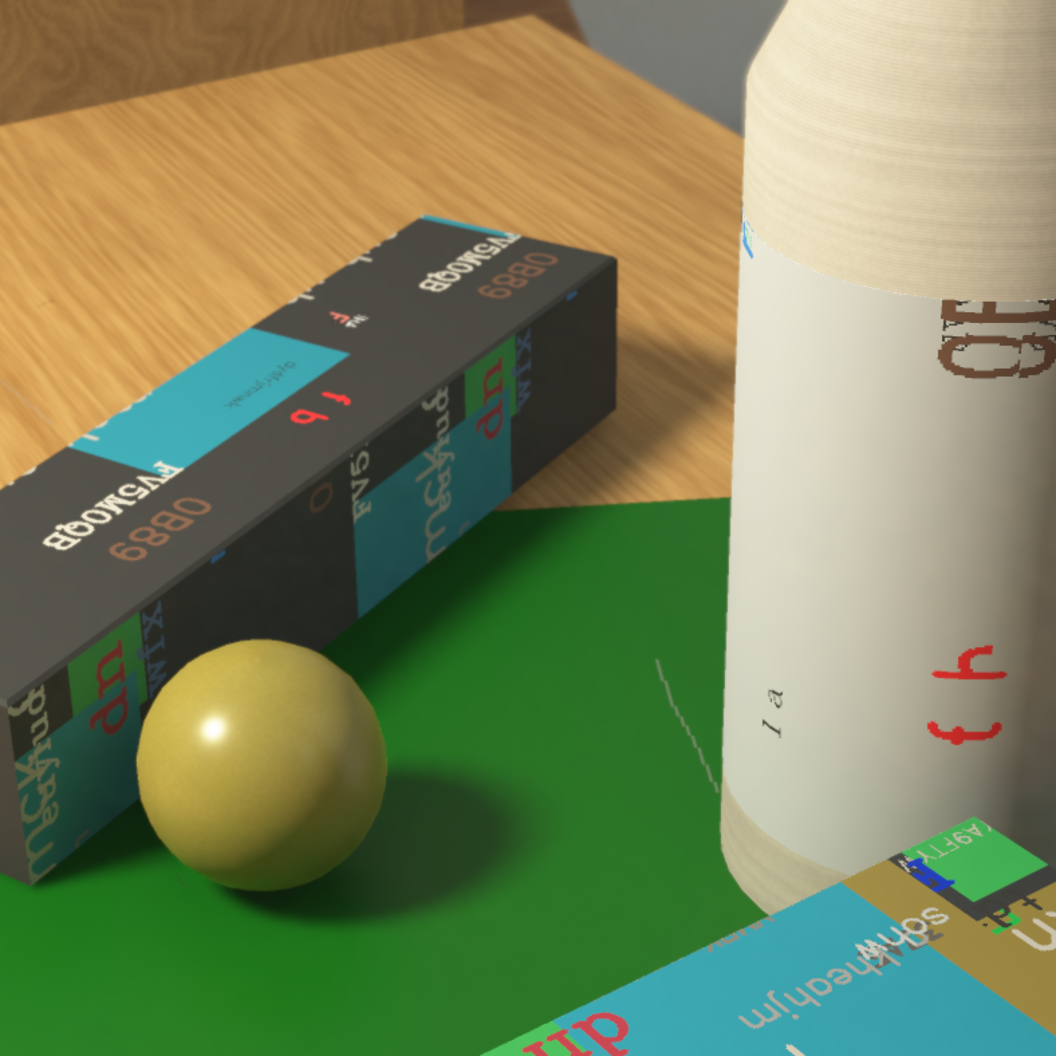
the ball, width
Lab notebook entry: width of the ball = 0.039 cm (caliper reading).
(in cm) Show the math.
0.039 cm can't be right, so I'll go by the picture.
Depth ≈ 40.4 cm
Opposite edges: (137, 765), (385, 765)
Size in the image = 385 − 137 = 248 px
Focal length ≈ 2590 px
Physical size = depth × size in the image ÷ focal length = 40.4 × 248 ÷ 2590 = 3.9 cm
